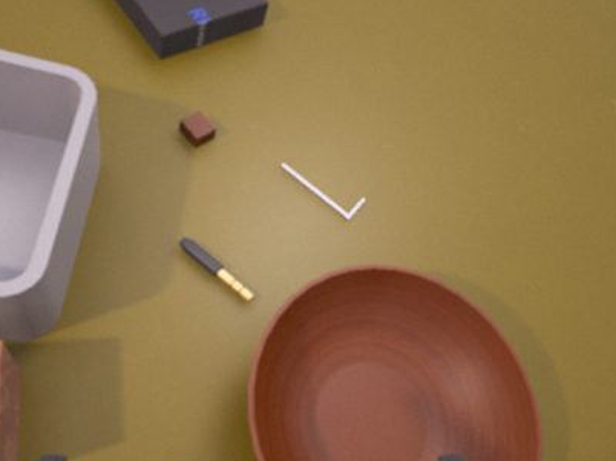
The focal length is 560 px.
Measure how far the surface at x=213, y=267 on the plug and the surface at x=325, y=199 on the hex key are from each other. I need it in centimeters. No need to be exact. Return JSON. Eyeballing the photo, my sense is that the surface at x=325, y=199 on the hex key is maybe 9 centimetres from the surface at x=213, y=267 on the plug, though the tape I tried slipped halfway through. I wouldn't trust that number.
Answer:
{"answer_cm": 11}
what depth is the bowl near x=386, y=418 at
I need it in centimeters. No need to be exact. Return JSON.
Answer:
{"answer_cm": 37}
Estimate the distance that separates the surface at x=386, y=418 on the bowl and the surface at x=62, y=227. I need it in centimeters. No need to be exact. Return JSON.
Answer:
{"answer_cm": 24}
